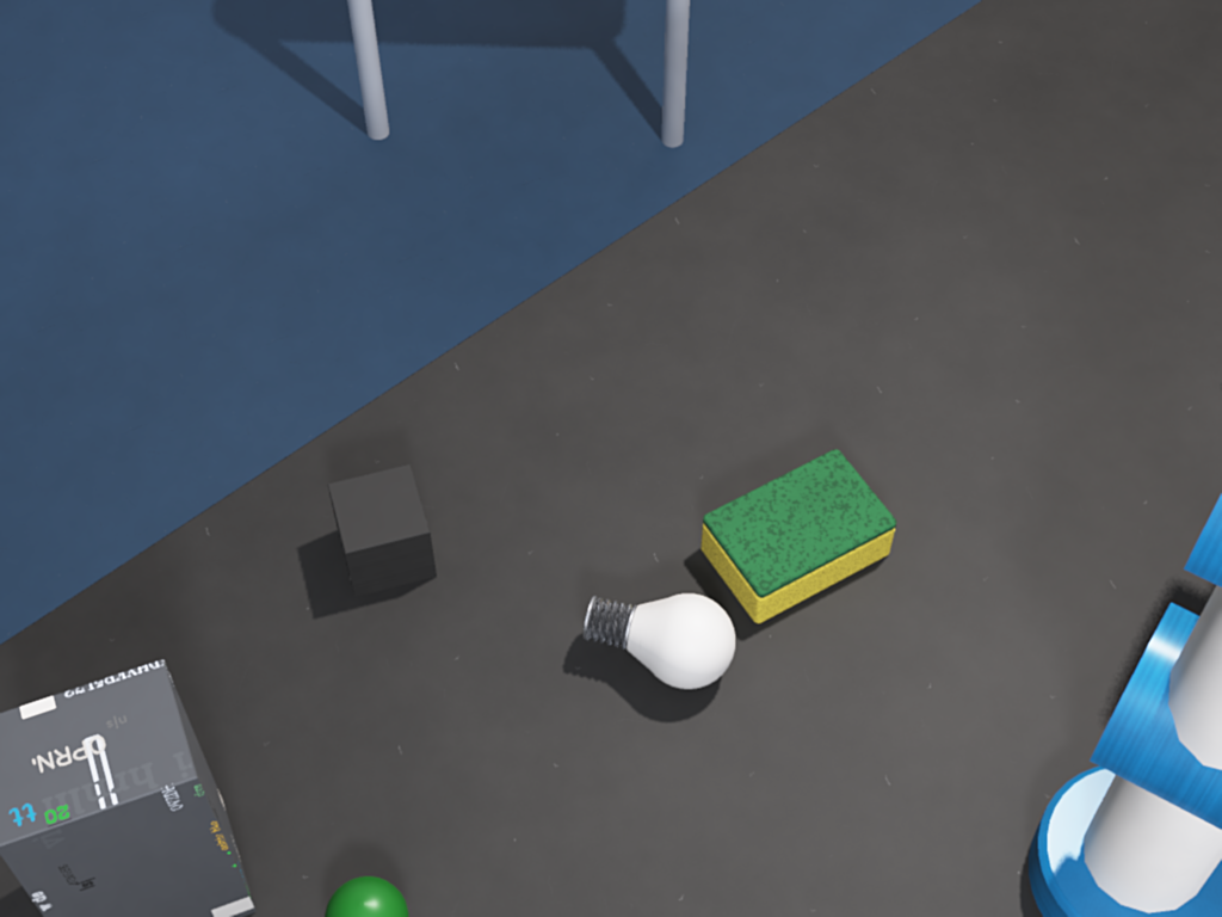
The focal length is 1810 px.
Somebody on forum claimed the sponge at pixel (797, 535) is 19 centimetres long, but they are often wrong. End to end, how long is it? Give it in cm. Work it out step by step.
Distance ≈ 105.1 cm
Endpoints: (721, 575), (873, 493)
Size in the image = sqrt((873 - 721)^2 + (575 - 493)^2) = 173 px
Real size = distance * size in the image / focal length = 105.1 * 173 / 1810 = 10.0 cm
